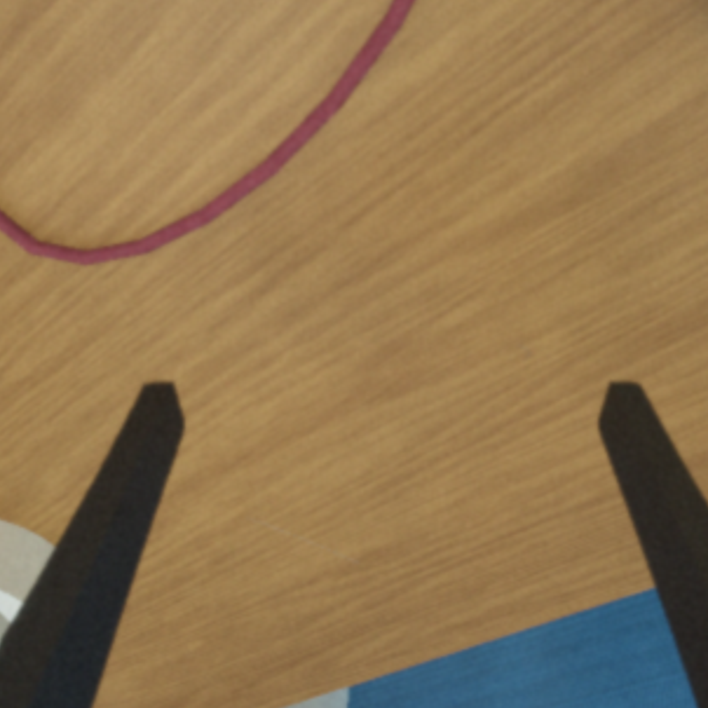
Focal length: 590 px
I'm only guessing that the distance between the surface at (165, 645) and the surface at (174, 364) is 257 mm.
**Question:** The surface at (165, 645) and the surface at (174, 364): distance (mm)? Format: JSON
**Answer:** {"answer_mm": 152}

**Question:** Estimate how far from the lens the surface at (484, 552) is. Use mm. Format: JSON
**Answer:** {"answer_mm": 196}

